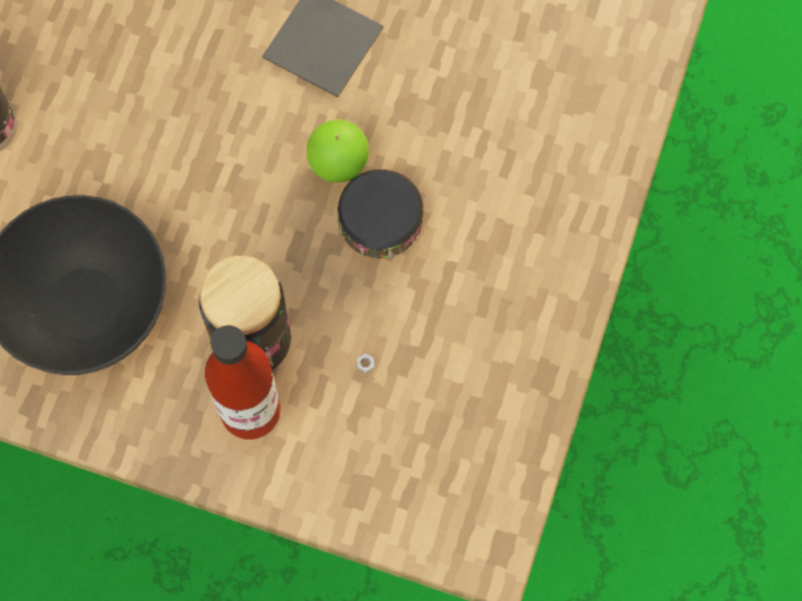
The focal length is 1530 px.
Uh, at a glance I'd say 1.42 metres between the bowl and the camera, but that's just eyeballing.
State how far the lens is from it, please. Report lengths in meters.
Depth: 1.55 metres.

